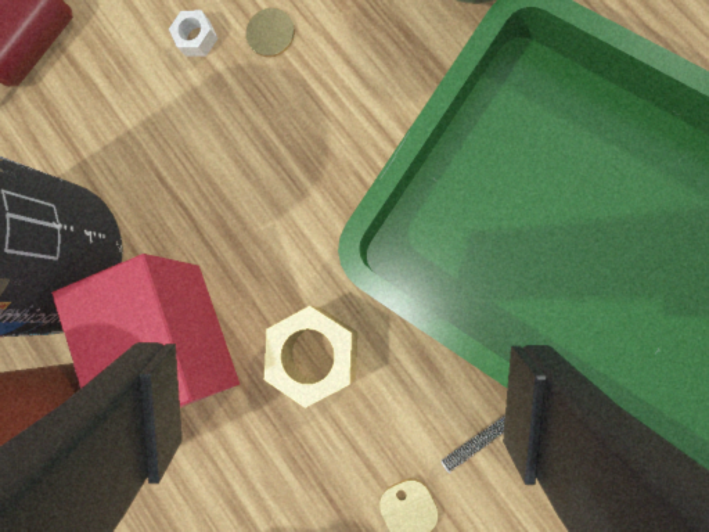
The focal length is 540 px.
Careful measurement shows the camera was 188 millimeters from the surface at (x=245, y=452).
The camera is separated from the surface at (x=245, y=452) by 188 millimeters.
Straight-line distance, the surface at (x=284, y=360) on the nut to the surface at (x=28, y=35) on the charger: 155 millimeters.
